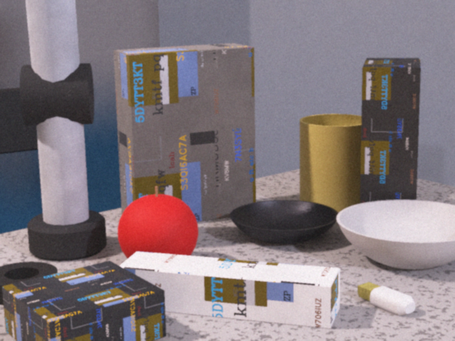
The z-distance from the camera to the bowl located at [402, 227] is 92.9 cm.
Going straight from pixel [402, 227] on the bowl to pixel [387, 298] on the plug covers 19.9 cm.
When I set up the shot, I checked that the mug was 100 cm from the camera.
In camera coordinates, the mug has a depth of 100 cm.
